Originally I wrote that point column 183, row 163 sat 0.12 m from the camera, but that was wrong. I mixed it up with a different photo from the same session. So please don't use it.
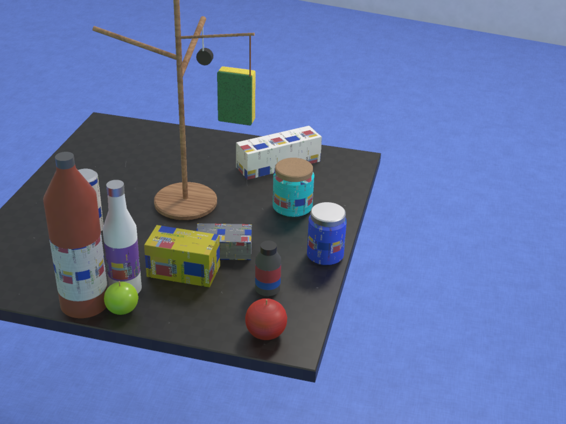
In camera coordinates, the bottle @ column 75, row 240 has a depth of 1.39 m.
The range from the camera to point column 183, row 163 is 1.75 m.
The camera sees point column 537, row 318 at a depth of 2.76 m.
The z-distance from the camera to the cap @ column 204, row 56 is 1.78 m.
